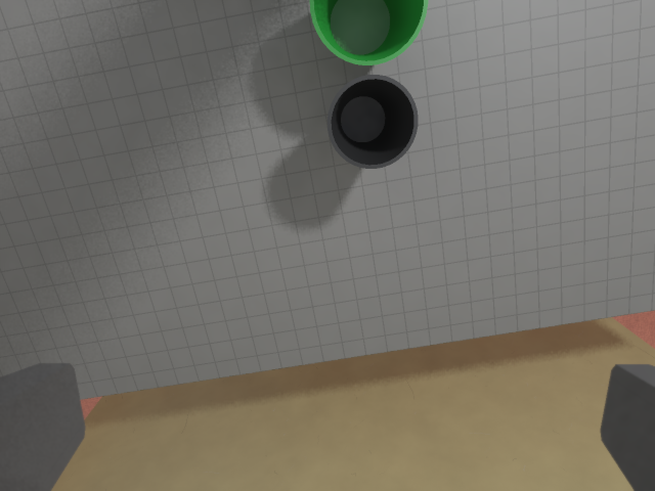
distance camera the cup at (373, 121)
About 40.7 cm
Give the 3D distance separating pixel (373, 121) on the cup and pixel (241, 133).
About 12.5 cm
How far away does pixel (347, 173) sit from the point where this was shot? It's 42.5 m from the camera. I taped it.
It looks closer to 42.5 cm, so I'd double-check that 42.5 m.
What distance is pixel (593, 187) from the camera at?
About 43.1 cm
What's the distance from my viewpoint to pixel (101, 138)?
About 41.4 cm
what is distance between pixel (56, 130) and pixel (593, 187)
About 52 cm
